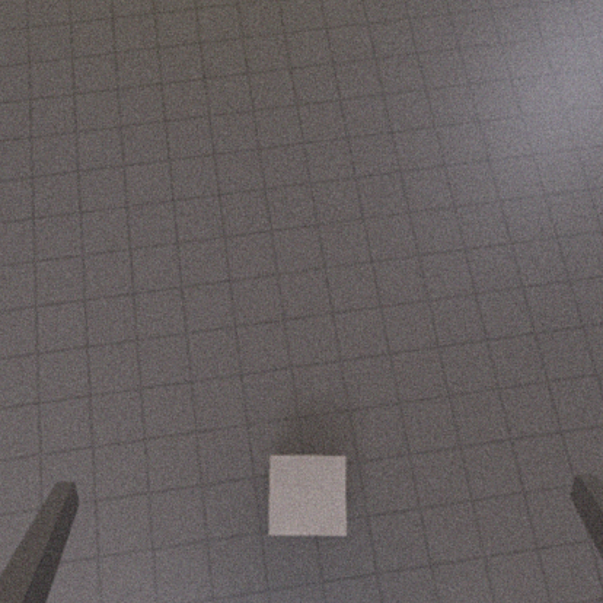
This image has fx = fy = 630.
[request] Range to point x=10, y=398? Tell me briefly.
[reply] Somewhere near 24.8 centimetres.
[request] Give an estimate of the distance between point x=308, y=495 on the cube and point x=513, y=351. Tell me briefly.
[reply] approx 10.6 centimetres
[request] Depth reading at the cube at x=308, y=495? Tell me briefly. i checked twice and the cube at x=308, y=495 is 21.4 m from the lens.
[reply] 21.4 m can't be right. It looks like about 21.4 centimetres.
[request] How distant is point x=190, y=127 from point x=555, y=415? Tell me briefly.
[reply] ~20 centimetres
